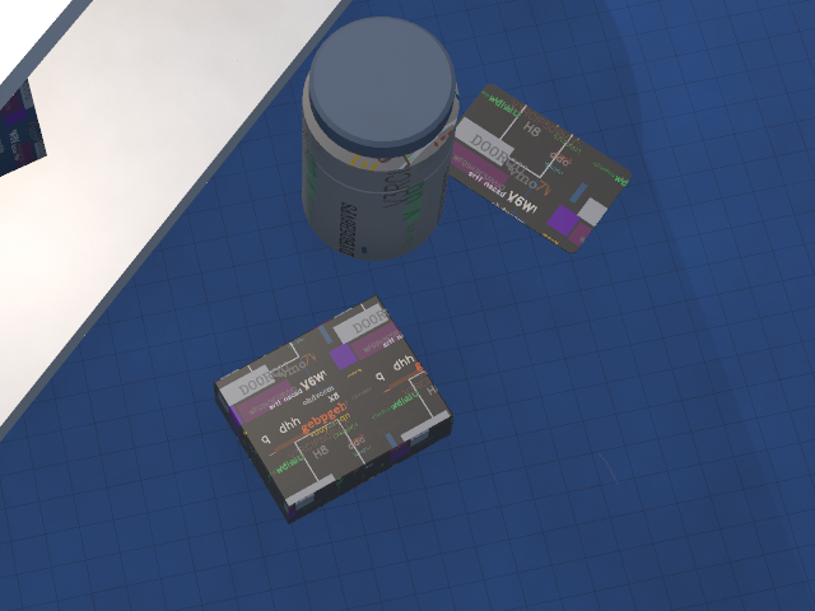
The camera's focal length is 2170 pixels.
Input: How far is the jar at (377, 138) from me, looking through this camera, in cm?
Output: 93.4 cm from the camera.
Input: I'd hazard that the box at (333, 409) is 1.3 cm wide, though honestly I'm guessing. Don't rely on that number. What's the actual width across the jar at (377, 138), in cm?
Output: That'd be about 6.6 cm.
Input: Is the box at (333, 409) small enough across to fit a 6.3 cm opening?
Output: no
